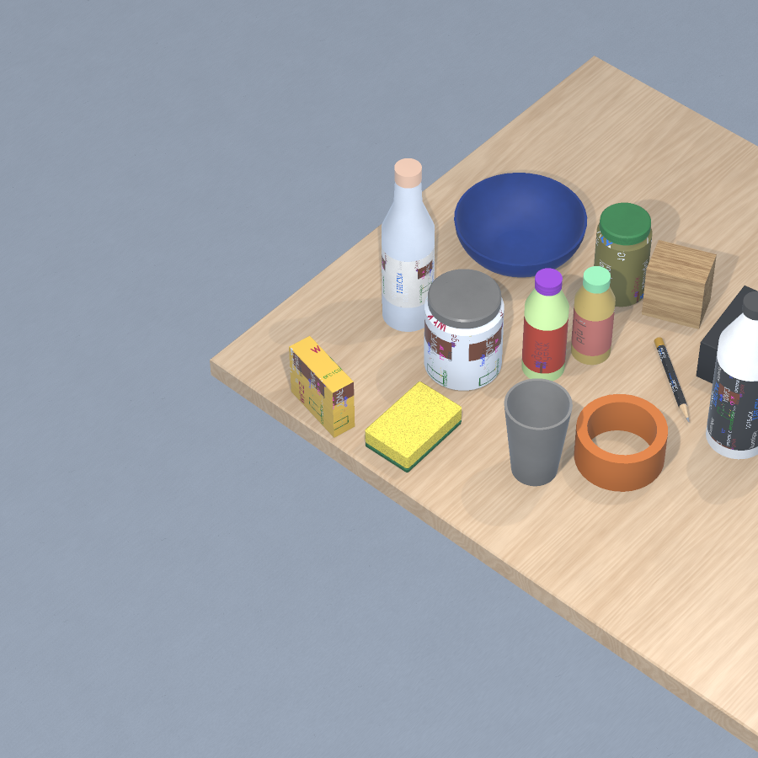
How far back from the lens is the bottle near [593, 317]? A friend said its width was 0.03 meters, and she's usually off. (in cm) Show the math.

True span ≈ 4.4 cm
Endpoints: (574, 313), (613, 317)
Span in pixels = √((613 − 574)² + (317 − 313)²) = 39 px
Focal length ≈ 2420 px
Distance = focal length × true span ÷ span in pixels = 2420 × 4.4 ÷ 39 = 273.0 cm
